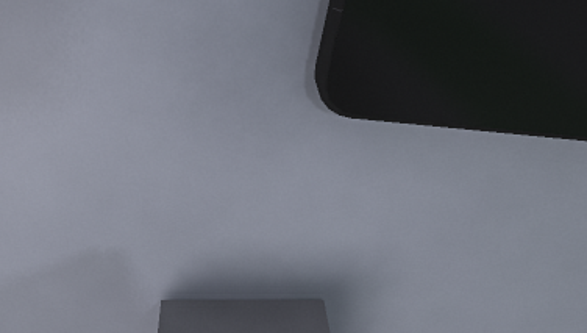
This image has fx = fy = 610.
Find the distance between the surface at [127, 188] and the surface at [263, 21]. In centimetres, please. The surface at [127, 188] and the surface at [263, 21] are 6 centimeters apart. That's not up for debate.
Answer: 6 centimeters.
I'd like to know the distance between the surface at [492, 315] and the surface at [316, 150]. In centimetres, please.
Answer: Roughly 8.9 centimeters.
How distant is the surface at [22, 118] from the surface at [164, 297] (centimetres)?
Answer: Roughly 7.4 centimeters.
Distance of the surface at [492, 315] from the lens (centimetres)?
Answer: Roughly 20.6 centimeters.
